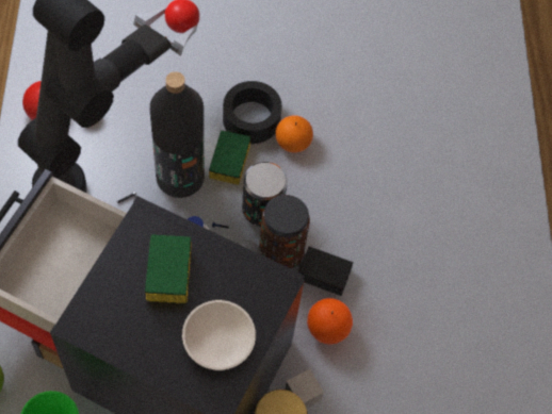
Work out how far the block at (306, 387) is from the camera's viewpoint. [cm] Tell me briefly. Close to 163 centimetres.
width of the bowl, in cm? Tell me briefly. Around 10 centimetres, I'd say.
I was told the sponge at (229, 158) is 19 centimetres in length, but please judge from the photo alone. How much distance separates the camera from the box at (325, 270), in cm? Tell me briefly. Depth: 175 centimetres.
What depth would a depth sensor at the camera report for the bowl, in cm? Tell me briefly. The depth is 144 centimetres.
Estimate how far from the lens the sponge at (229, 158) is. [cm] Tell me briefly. Roughly 186 centimetres.
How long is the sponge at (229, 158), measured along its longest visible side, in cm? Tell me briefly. 9 centimetres or so.
